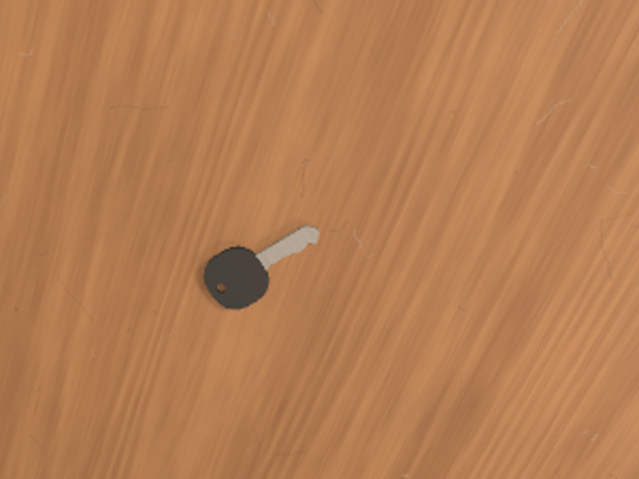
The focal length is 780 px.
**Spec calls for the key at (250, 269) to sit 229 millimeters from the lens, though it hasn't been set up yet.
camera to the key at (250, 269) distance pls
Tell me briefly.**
It's about 311 millimeters away.

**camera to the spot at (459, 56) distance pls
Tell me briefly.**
293 millimeters or so.

